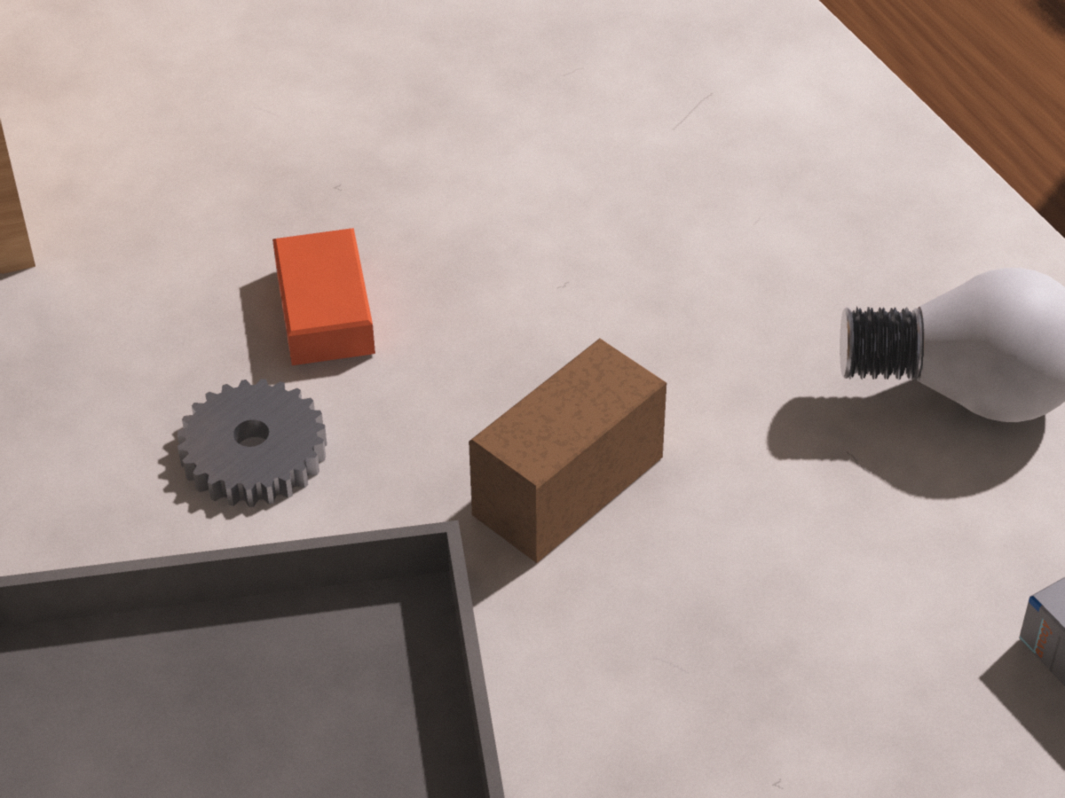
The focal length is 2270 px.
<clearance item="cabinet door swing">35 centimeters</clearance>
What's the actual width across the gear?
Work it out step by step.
Distance ≈ 78.4 cm
Opposite edges: (179, 453), (325, 431)
Apparent span = √((325 - 179)² + (453 - 431)²) = 148 px
Real span = distance × apparent span / focal length = 78.4 × 148 / 2270 = 5.1 cm
